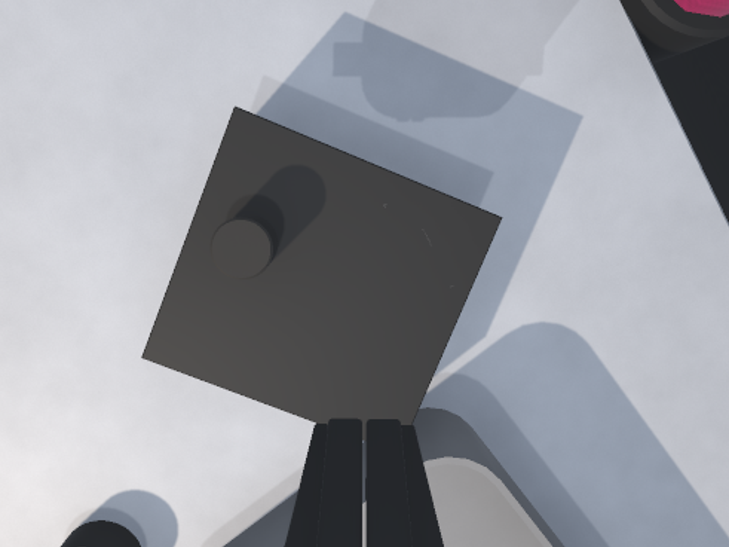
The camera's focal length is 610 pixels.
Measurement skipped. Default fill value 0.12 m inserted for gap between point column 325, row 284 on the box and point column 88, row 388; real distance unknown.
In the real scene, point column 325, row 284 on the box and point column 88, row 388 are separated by 0.161 m, point to point.
